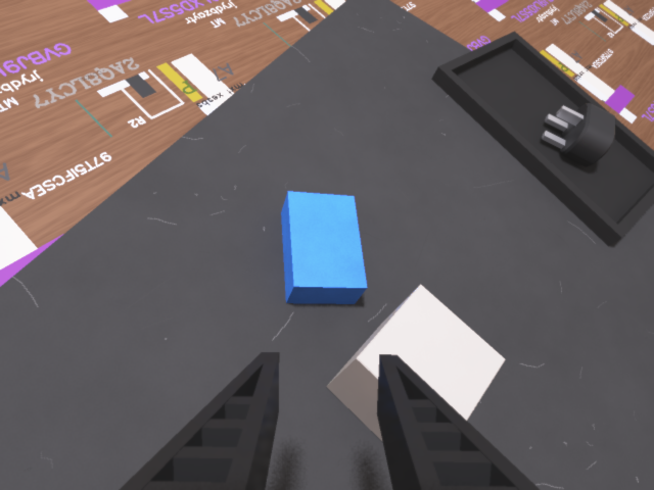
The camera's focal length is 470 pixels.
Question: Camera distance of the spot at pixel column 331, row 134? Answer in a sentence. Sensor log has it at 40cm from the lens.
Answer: The spot at pixel column 331, row 134 has a depth from the camera of 40cm.

